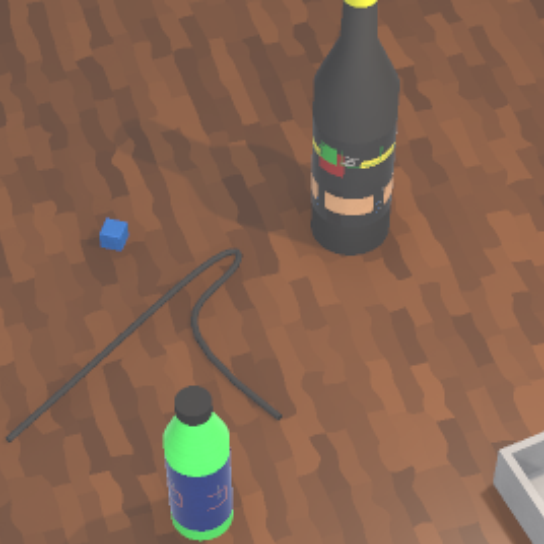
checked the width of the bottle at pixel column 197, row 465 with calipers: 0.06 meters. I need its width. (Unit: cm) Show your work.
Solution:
Actual size = 6.0 cm (as stated)
Answer: 6.0 cm
